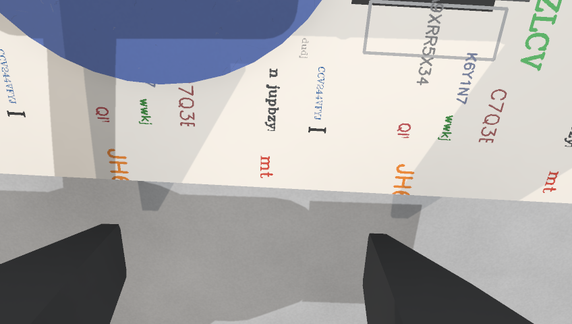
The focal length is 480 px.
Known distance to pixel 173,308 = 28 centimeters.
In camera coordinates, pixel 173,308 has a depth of 28 centimeters.
